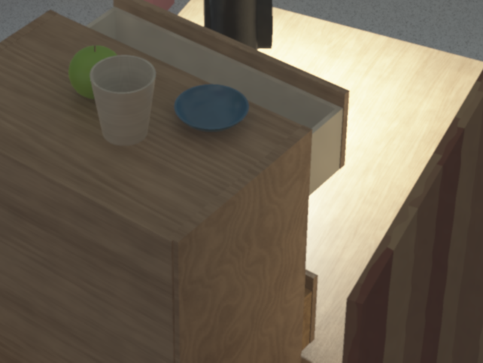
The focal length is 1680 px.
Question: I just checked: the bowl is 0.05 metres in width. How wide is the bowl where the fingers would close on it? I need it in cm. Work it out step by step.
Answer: Physical size = 5.0 cm (from the question)
So the width is 5.0 cm.
